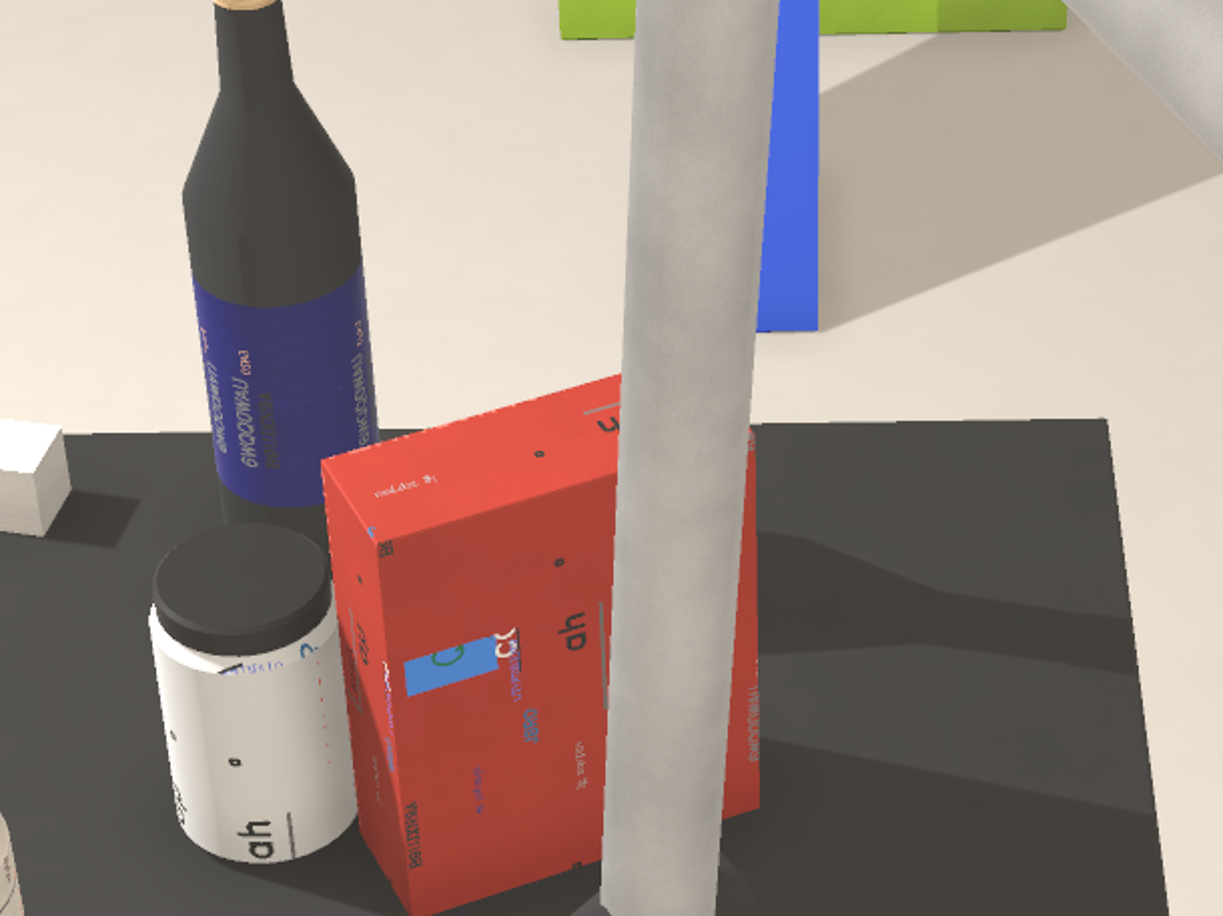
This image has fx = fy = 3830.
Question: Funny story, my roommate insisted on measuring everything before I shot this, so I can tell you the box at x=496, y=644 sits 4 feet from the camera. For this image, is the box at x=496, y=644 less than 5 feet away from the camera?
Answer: Yes

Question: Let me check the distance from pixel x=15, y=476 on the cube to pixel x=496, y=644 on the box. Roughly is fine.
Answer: It comes to 1 foot.

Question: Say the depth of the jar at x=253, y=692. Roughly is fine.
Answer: It's 4 feet away.

